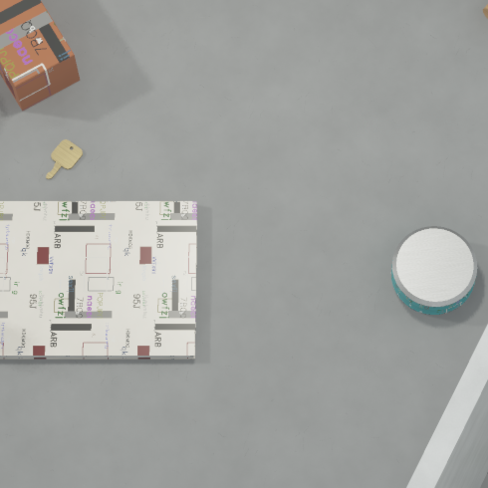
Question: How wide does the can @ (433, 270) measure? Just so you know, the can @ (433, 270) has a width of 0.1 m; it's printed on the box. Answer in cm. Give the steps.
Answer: Real span ≈ 10.0 cm (from the question)
There's nothing to calculate: the width is 10.0 cm.
